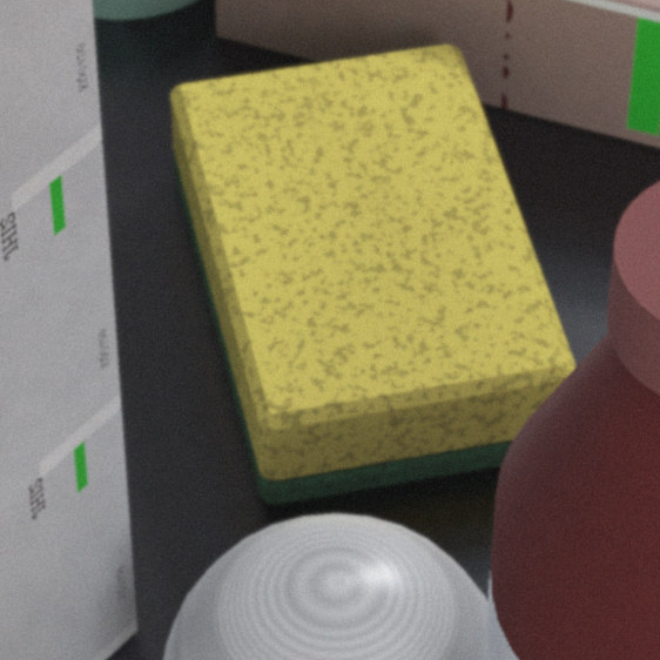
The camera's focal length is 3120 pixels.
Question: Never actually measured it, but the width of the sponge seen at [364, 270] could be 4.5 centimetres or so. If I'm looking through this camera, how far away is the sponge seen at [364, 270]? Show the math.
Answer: Physical span ≈ 6.1 cm
Endpoints: (210, 309), (524, 226)
Span in pixels = √((524 - 210)² + (309 - 226)²) = 325 px
Distance from the camera = focal length · physical span / span in pixels = 3120 · 6.1 / 325 = 58.6 cm
